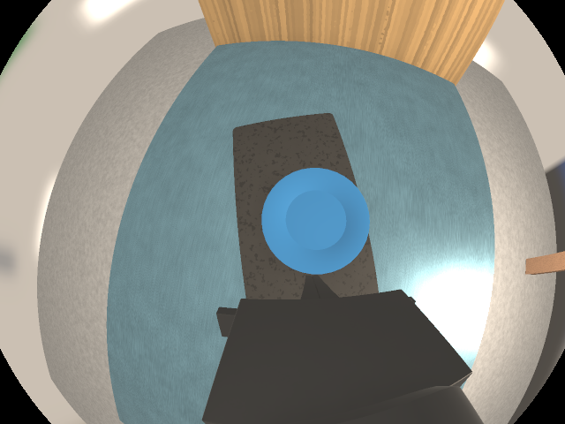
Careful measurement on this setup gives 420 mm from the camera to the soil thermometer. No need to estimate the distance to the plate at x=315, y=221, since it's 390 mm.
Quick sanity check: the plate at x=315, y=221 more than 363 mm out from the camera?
Yes.
